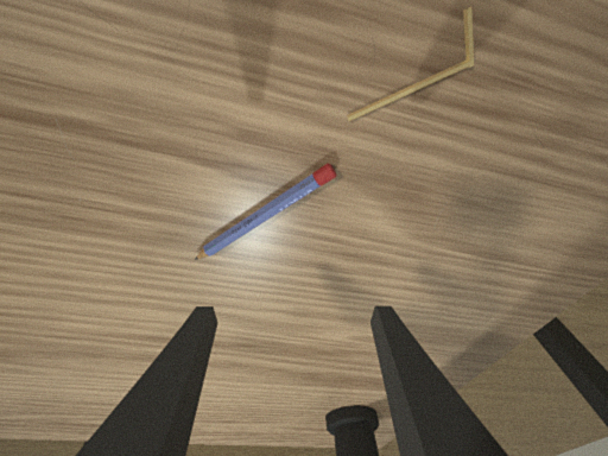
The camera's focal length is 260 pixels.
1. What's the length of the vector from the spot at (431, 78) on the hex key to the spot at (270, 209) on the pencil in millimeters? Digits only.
126
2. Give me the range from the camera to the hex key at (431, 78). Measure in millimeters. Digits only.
147
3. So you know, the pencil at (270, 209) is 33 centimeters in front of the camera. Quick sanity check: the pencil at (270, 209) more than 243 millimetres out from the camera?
yep
